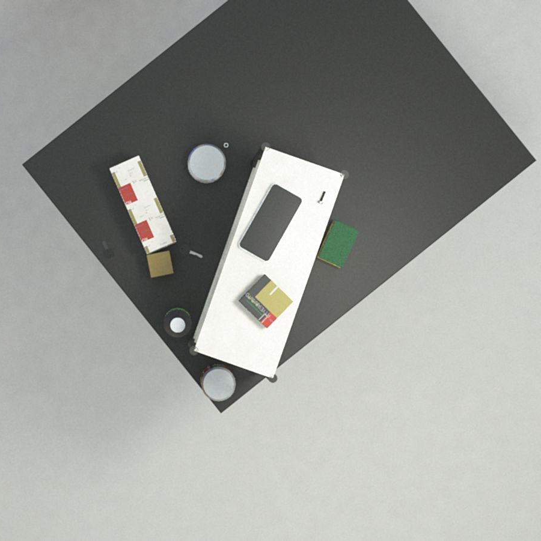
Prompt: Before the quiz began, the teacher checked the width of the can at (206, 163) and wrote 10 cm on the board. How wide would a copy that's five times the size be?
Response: 50 cm.

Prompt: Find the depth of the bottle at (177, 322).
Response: 258 cm.

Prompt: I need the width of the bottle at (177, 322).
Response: 7 cm.

